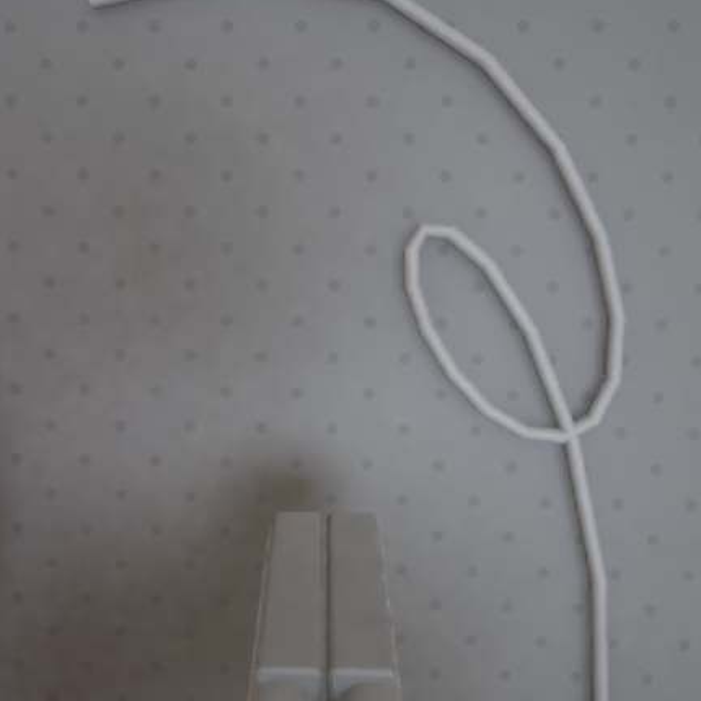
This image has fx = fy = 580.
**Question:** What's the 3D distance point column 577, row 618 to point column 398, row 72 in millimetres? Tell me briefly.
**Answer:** 117 mm

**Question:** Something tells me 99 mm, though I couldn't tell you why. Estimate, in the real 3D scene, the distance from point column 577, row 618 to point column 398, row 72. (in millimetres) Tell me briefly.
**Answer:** I get 117 mm.

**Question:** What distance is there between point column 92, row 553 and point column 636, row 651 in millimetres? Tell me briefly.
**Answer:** About 115 mm, straight-line.

